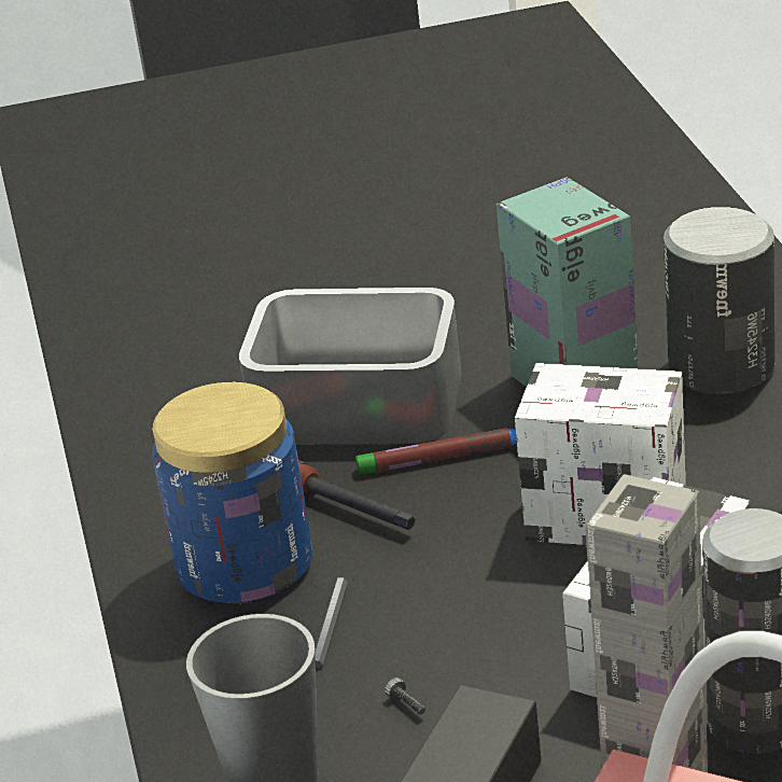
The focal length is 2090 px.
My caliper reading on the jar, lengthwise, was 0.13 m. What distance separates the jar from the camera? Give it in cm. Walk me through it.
Actual size: about 13.0 cm (from the question)
Edge pixels: (211, 385), (254, 601)
Apparent size = sqrt((254 - 211)^2 + (601 - 385)^2) = 220 px
Distance from the camera = focal length * actual size / apparent size = 2090 * 13.0 / 220 = 123.5 cm
